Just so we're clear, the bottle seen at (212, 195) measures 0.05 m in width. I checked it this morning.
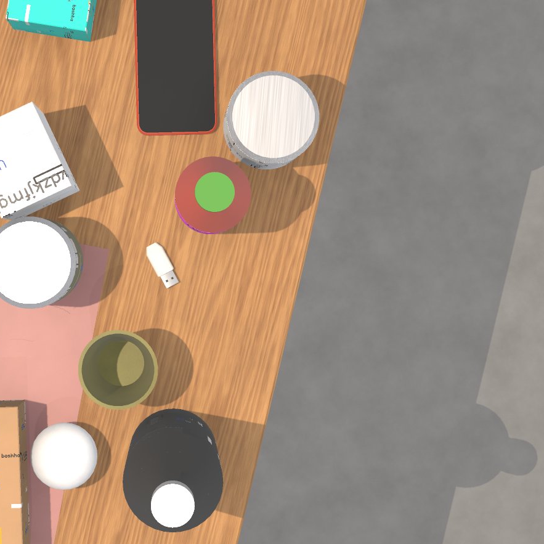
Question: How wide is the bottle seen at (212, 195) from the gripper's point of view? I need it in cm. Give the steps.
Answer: Actual span ≈ 5.0 cm (given)
Answer: 5.0 cm
